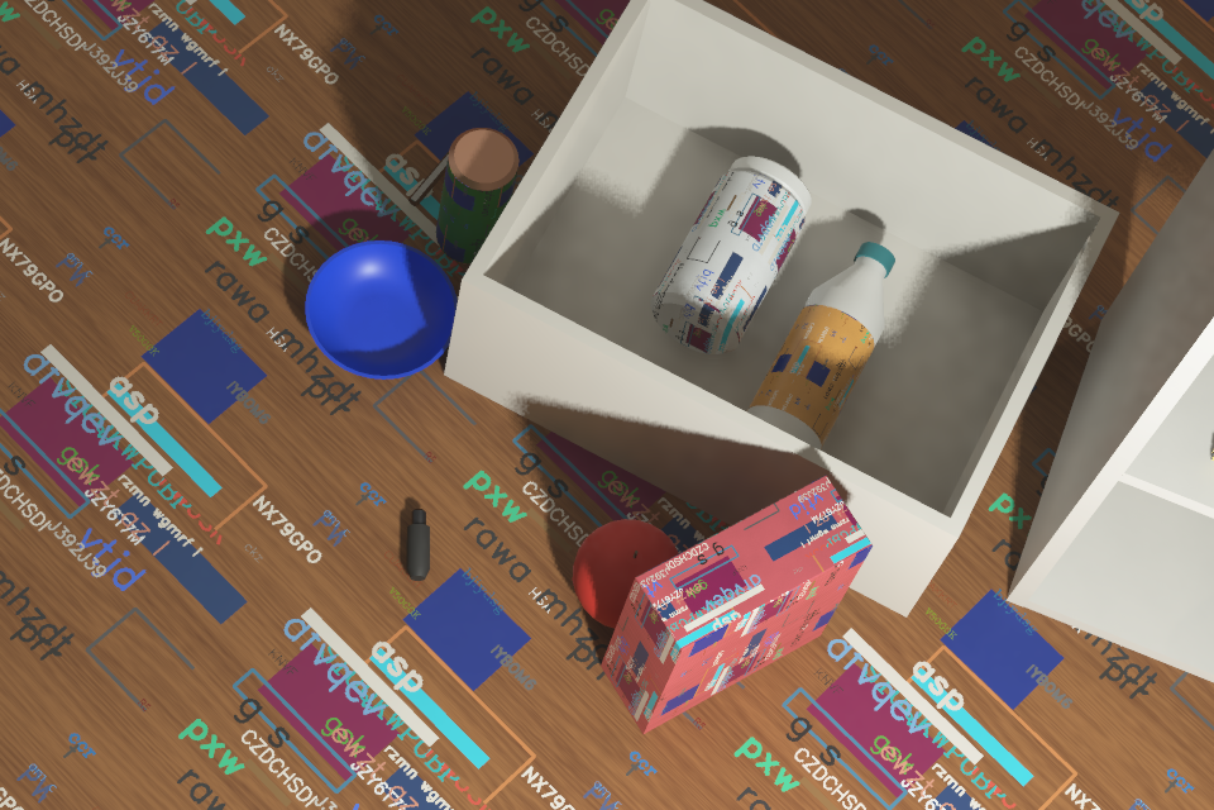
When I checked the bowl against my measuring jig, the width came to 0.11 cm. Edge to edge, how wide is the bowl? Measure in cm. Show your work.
0.11 cm can't be right, so I'll go by the picture.
Distance ≈ 231.4 cm
Endpoints: (306, 295), (453, 323)
Size in the image = √((453 − 306)² + (323 − 295)²) = 150 px
Focal length ≈ 3010 px
Real size = distance × size in the image / focal length = 231.4 × 150 / 3010 = 11.5 cm
